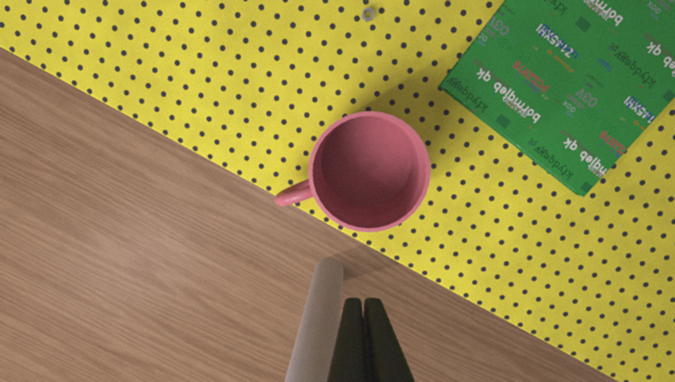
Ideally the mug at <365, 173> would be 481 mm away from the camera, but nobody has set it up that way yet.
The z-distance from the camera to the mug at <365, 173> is 350 mm.
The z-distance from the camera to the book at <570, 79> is 319 mm.
